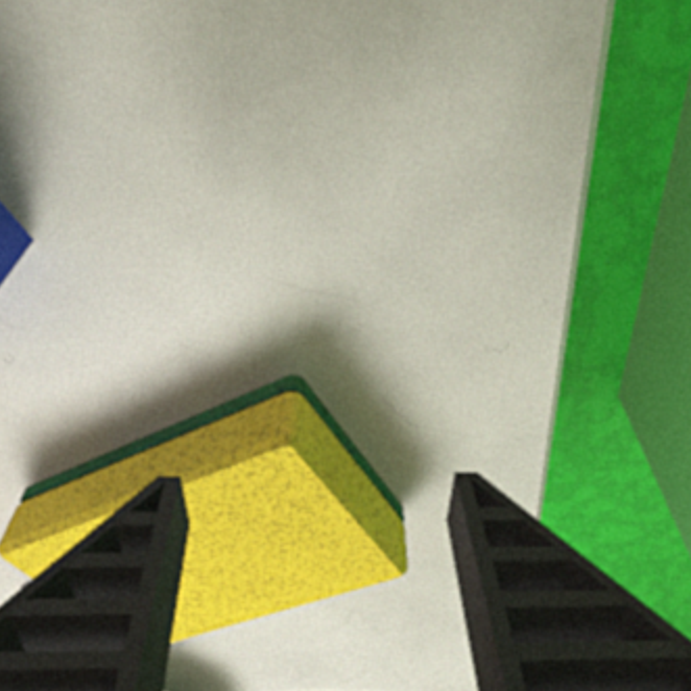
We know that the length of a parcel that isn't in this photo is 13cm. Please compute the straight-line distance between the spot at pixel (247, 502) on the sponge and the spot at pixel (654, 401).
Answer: 94.3cm
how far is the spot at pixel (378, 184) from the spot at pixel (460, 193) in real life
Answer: 1.7cm
